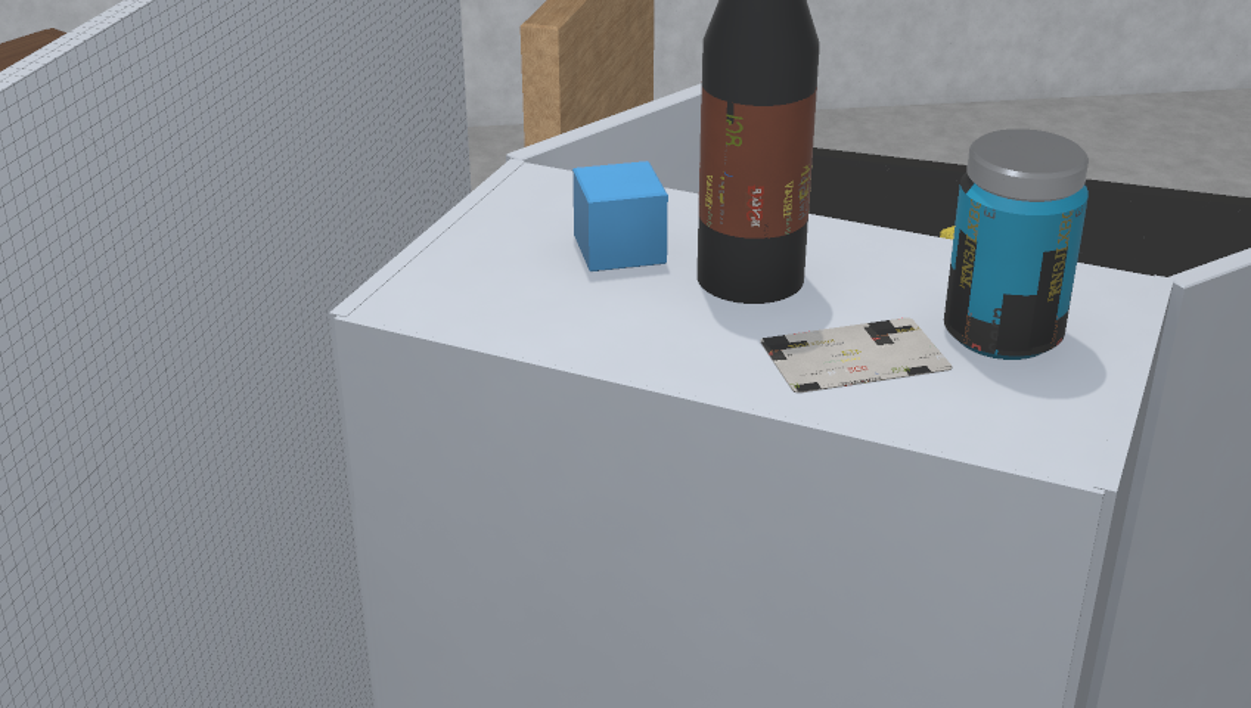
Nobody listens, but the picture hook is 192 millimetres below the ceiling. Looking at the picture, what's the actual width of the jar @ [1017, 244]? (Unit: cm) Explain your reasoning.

Depth ≈ 77.9 cm
Endpoints: (954, 234), (1077, 254)
Size in pixels = sqrt((1077 - 954)^2 + (254 - 234)^2) = 125 px
Focal length ≈ 1570 px
True size = depth * size in pixels / focal length = 77.9 * 125 / 1570 = 6.2 cm
